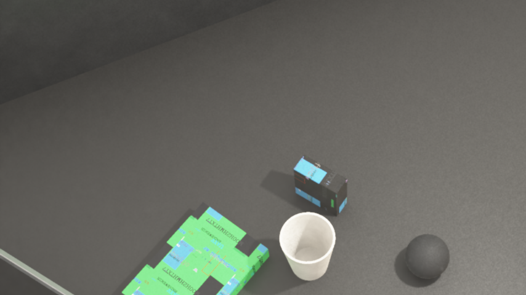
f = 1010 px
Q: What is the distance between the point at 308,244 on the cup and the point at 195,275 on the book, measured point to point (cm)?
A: It comes to 18 cm.
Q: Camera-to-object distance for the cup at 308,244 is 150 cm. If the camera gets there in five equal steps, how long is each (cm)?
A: Going by the figure you gave, it's 30 cm.
